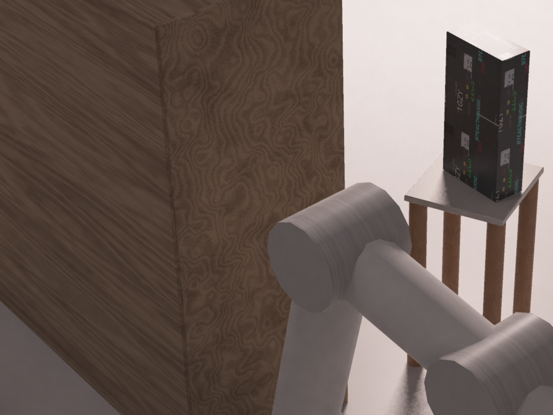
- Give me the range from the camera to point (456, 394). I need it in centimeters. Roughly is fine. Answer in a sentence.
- The depth at point (456, 394) is 126 centimeters.
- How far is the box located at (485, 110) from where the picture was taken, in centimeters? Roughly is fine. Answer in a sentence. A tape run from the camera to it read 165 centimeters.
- Measured from the camera, the box located at (485, 110) is 165 centimeters away.
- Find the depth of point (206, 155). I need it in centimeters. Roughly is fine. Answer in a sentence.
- The depth of point (206, 155) is 148 centimeters.
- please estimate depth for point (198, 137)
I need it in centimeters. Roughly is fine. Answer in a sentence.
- Relative to the camera, point (198, 137) sits at a depth of 147 centimeters.
